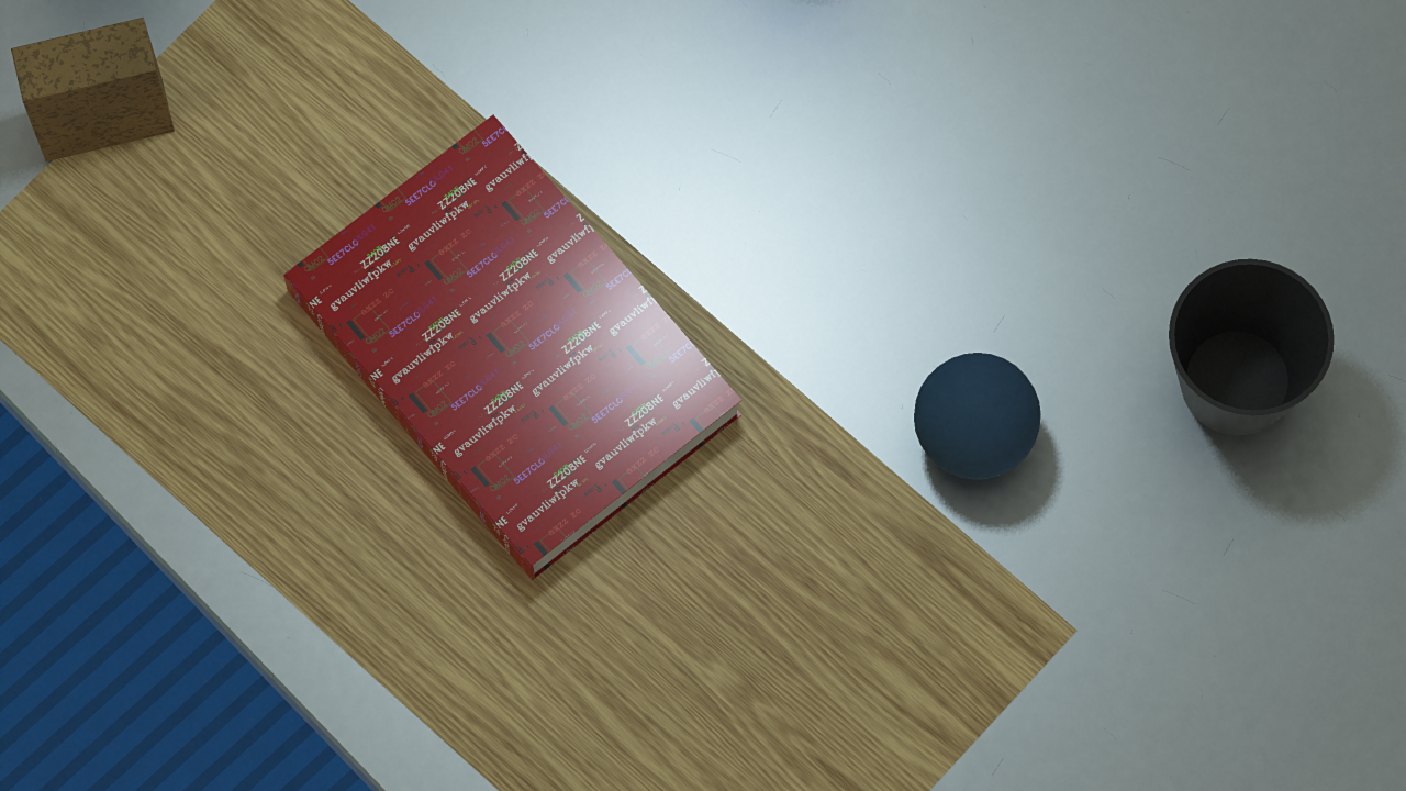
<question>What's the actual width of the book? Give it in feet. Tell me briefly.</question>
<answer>Somewhere near 0.5 feet.</answer>
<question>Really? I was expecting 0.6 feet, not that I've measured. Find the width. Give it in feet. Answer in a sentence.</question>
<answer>My estimate is 0.5 feet.</answer>
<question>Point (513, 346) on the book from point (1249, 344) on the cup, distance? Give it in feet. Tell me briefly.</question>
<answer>About 1.3 feet apart.</answer>
